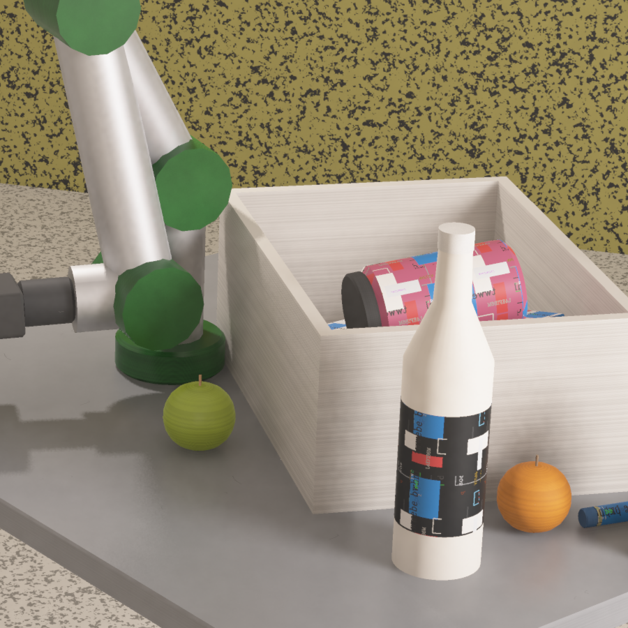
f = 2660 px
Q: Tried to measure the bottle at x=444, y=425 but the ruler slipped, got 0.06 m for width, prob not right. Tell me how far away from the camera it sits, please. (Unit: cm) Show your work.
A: Actual span ≈ 7.6 cm
Edge pixels: (400, 398), (491, 403)
Span in the image = √((491 − 400)² + (403 − 398)²) = 91 px
Distance from the camera = focal length × actual span / span in the image = 2660 × 7.6 / 91 = 222.2 cm
